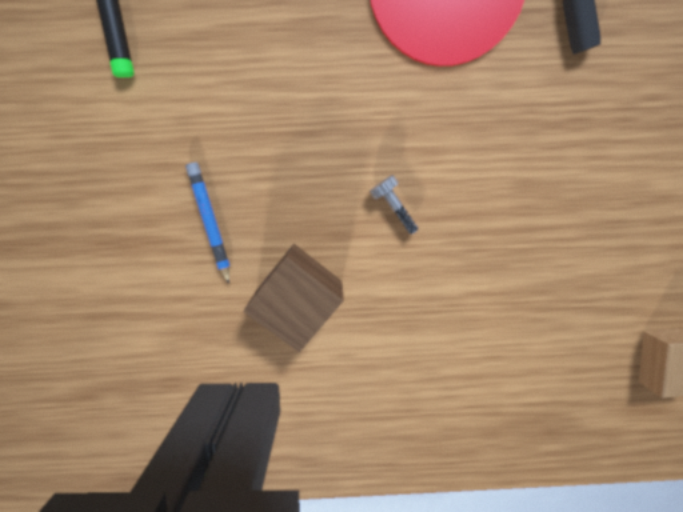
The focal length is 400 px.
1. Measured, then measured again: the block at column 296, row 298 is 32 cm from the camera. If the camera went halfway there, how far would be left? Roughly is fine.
Going by the figure you gave, it's 16 cm.
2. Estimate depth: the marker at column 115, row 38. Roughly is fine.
31 cm.
